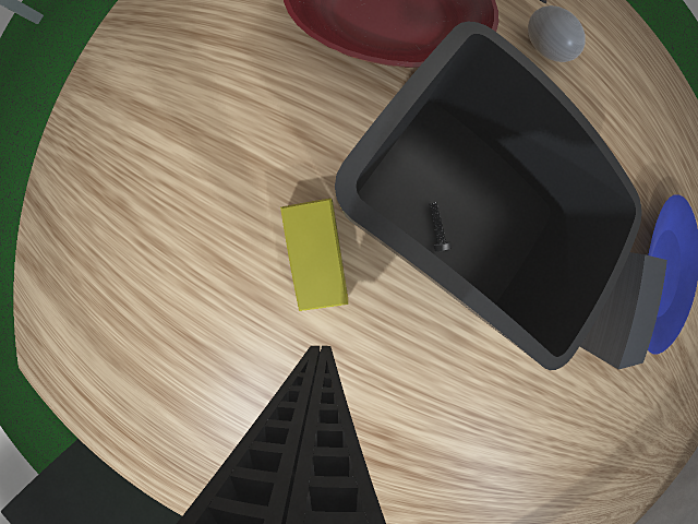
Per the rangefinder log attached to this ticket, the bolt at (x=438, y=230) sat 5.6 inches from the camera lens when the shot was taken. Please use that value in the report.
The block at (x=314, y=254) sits 5.4 inches from the camera.
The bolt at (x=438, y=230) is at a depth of 5.6 inches.
